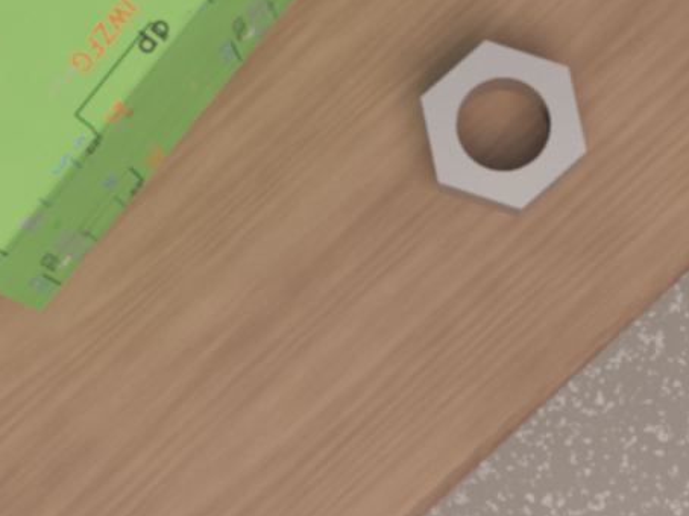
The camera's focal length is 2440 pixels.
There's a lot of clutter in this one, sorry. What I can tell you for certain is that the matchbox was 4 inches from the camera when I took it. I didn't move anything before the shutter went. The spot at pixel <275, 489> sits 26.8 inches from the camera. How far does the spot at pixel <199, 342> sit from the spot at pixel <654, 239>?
~5.1 inches.

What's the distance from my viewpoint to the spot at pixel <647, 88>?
~27 inches.

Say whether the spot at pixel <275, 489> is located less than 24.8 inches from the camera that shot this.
Nope.

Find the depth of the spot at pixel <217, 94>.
~27.3 inches.

